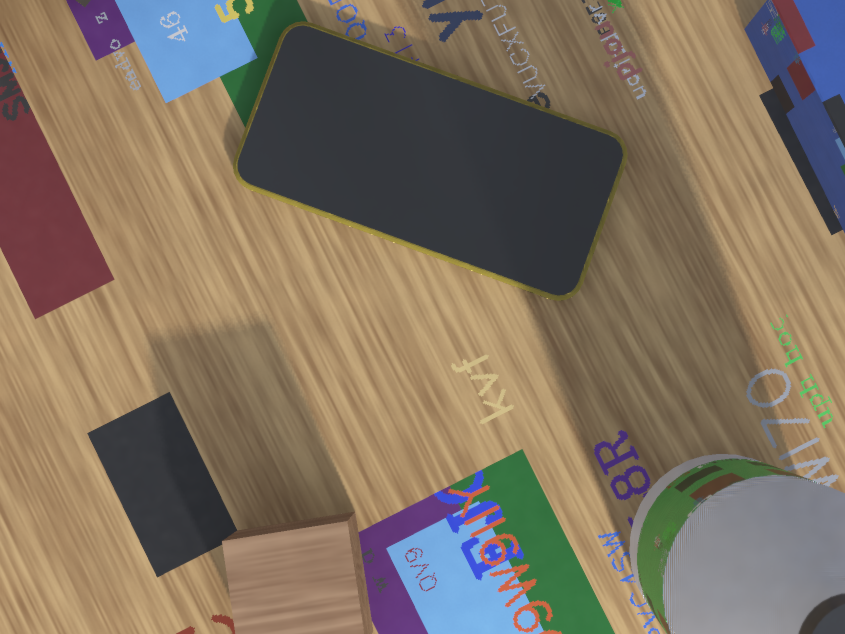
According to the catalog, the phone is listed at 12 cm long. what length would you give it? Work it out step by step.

Physical size = 12.0 cm (given)
So the length is 12.0 cm.
